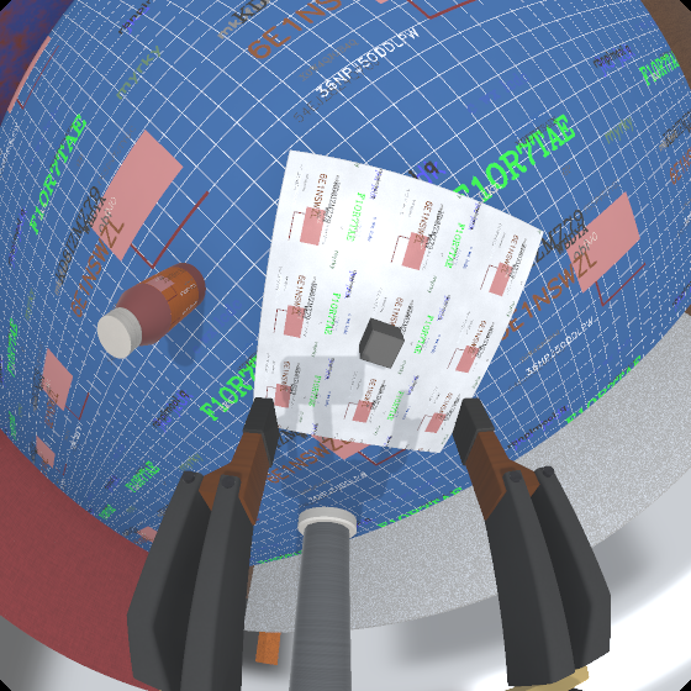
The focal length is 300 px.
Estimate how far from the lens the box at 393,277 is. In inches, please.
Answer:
~8.4 inches
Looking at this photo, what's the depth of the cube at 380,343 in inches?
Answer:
~8.3 inches
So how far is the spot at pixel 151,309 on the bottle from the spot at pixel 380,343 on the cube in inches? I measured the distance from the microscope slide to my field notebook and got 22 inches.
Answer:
~6.3 inches
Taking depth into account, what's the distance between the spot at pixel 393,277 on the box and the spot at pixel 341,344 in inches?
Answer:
~2.7 inches
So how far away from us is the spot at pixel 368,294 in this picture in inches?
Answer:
~8.7 inches
